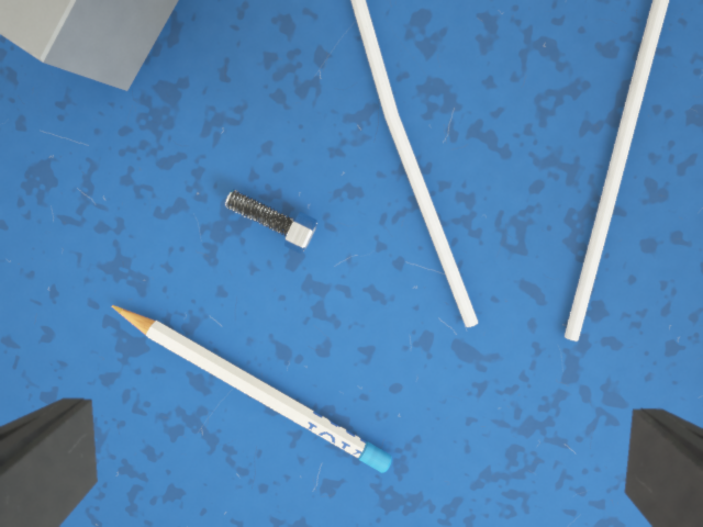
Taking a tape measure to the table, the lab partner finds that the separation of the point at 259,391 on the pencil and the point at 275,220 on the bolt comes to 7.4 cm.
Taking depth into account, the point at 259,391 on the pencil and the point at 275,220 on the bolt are 7.4 cm apart.
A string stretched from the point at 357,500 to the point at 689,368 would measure 15.4 cm.
